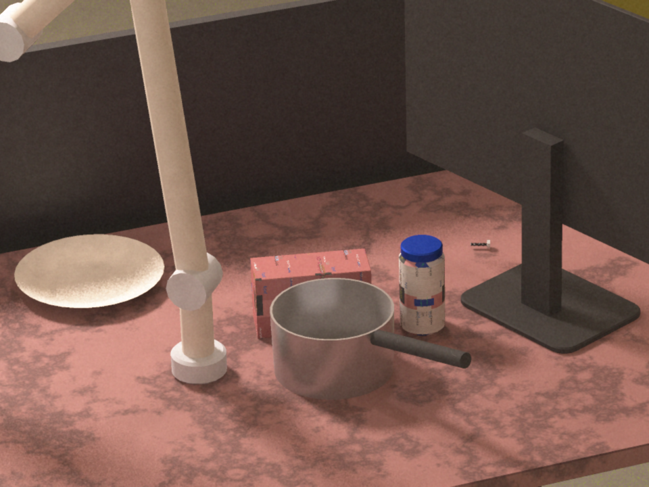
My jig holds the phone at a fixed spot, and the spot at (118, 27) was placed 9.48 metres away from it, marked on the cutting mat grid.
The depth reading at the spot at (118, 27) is 9.48 metres.
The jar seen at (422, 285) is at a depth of 5.55 metres.
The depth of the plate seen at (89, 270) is 5.85 metres.
